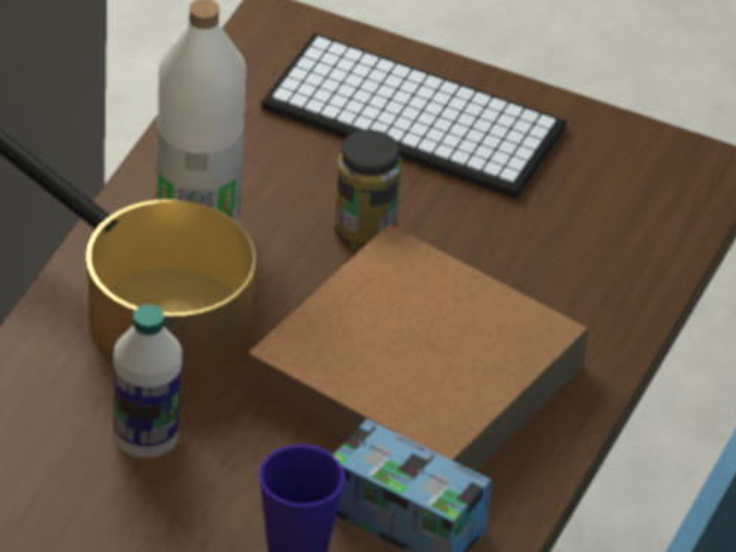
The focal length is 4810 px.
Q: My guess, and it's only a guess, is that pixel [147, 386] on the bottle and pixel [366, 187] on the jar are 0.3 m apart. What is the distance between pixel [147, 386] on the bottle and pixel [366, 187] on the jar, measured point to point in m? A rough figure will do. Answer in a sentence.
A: The 3D distance between pixel [147, 386] on the bottle and pixel [366, 187] on the jar comes to 0.4 m.
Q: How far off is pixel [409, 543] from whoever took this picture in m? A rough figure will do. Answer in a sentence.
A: Pixel [409, 543] sits 4.7 m from the camera.
